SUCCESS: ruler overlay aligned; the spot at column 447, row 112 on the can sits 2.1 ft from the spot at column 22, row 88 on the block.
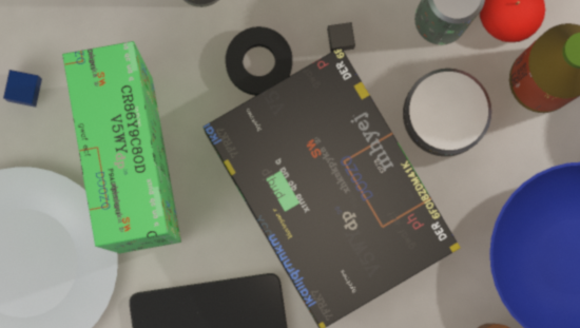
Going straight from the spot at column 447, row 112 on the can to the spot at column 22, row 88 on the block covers 2.1 ft.
